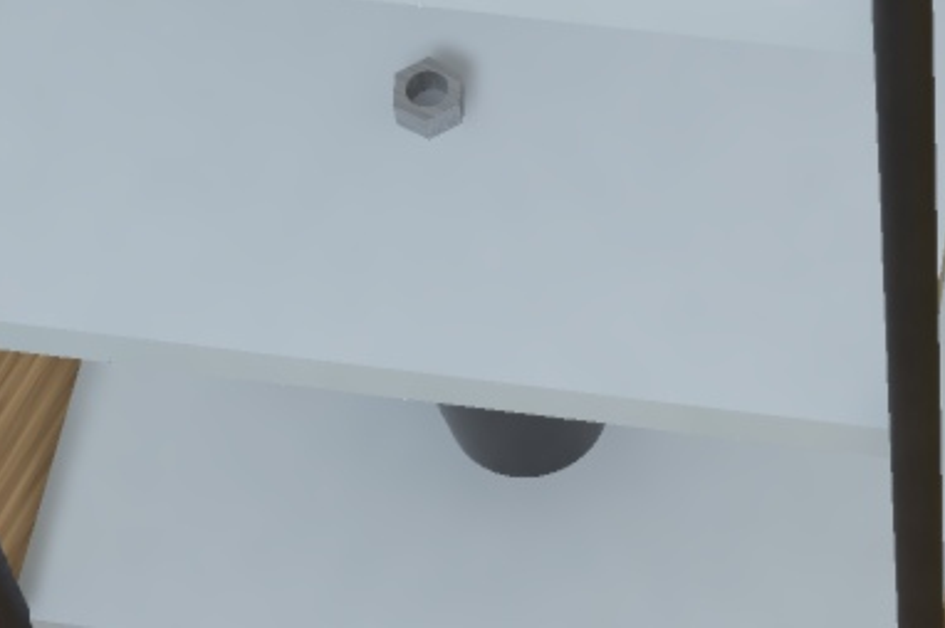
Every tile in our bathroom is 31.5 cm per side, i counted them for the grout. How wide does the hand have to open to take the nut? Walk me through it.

Distance from the camera ≈ 117.1 cm
Edge pixels: (394, 97), (463, 97)
Size in the image = 463 − 394 = 69 px
Focal length ≈ 4070 px
True size = distance from the camera × size in the image / focal length = 117.1 × 69 / 4070 = 2.0 cm
